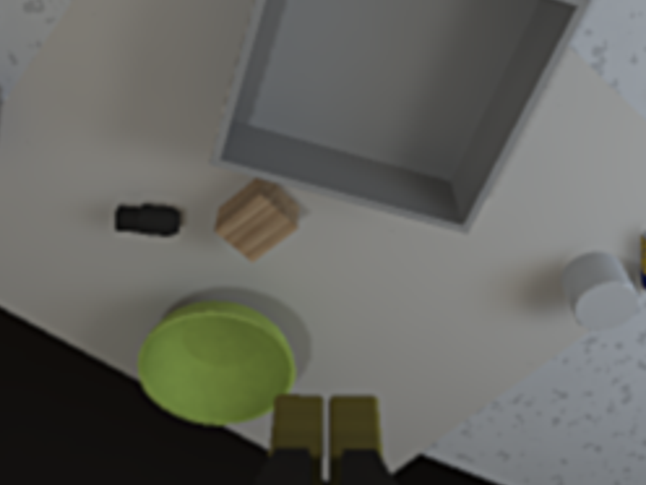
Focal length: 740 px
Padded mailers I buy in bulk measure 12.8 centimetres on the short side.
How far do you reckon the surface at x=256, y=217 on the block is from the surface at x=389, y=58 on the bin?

12.3 centimetres

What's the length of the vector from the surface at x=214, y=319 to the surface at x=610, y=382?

30.4 centimetres

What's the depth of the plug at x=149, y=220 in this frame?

46.1 centimetres

